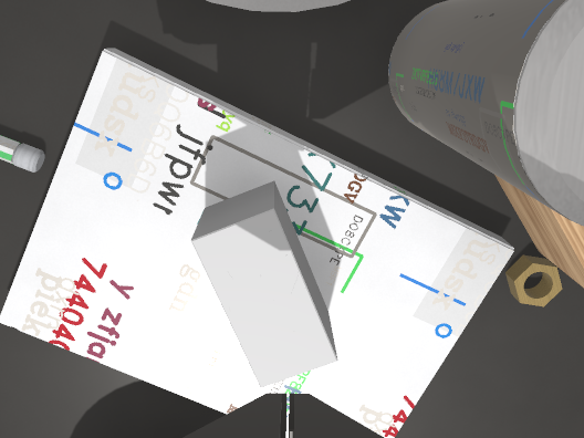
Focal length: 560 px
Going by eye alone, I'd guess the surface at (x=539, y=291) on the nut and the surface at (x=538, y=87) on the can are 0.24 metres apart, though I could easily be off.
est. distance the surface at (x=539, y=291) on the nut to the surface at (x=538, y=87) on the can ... 0.177 metres
